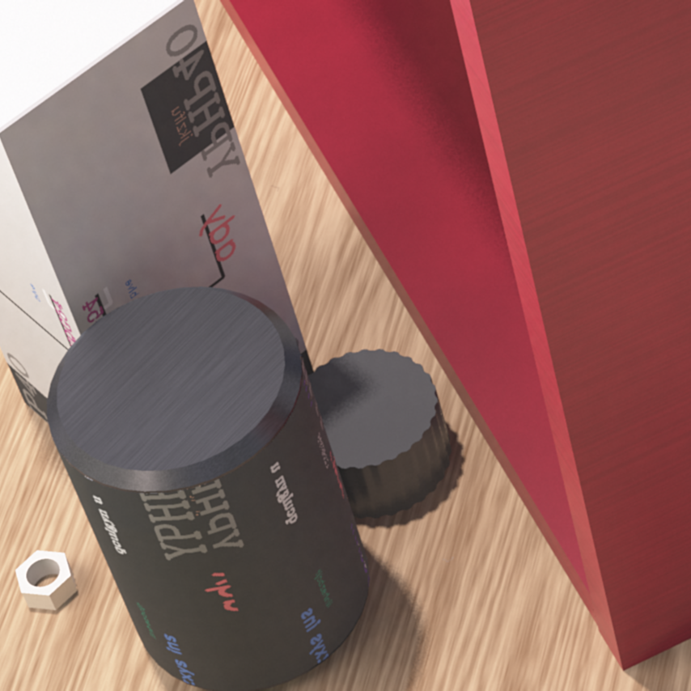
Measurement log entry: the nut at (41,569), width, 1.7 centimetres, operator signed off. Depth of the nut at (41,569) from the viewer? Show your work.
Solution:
Physical size = 1.7 cm, as given
Edge pixels: (20, 588), (72, 573)
Size in the image = sqrt((72 - 20)**2 + (588 - 573)**2) = 54 px
Focal length ~ 3110 px
Distance from the camera = focal length * physical size / size in the image = 3110 * 1.7 / 54 = 97.9 cm
